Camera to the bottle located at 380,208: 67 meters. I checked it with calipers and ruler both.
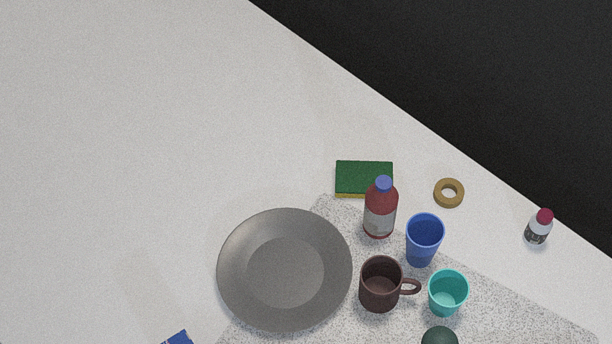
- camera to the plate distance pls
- ~1.43 meters
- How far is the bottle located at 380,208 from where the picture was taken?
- It looks closer to 1.37 meters, so I'd double-check that 67 meters.
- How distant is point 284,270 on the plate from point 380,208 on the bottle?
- ~0.22 meters
